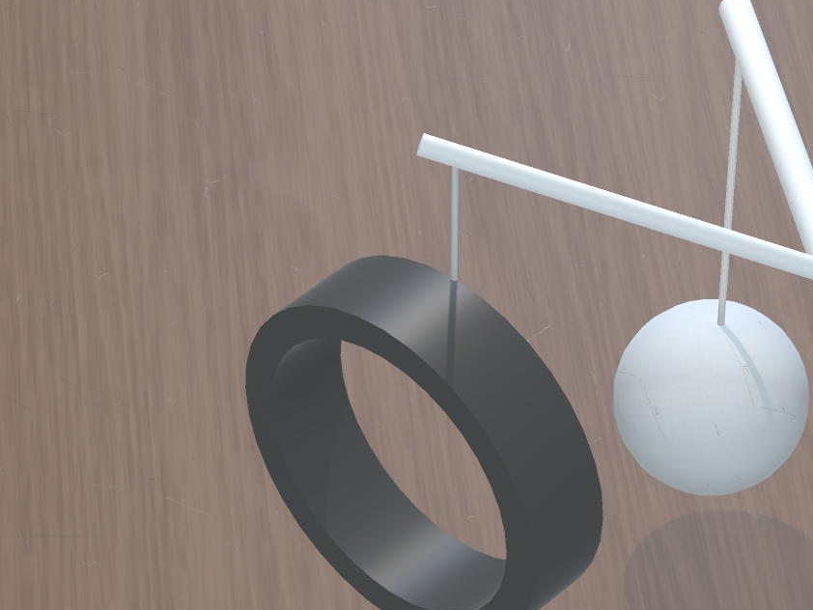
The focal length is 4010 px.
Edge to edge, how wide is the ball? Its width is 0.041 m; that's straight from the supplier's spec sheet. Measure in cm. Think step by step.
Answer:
Physical span = 4.1 cm (as stated)
Answer: 4.1 cm
